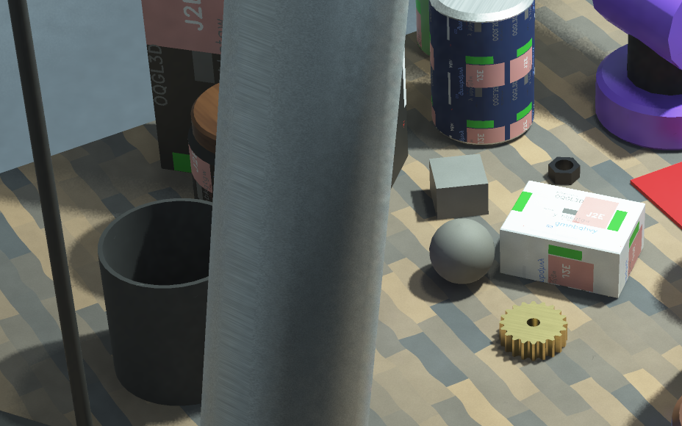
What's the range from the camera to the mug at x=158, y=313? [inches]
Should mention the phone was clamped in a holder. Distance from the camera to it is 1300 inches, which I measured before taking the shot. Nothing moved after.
I think there's been a mix-up: it looks like 50.1 inches, not 1300 inches.

